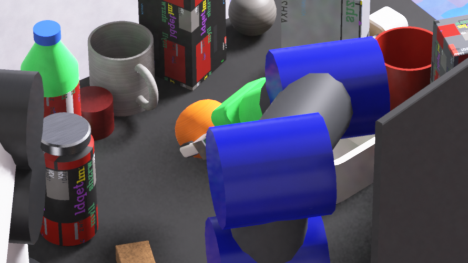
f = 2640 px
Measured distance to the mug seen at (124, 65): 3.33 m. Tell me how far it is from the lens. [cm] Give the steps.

Distance from the camera = 333.0 cm (given)
Answer: 333.0 cm
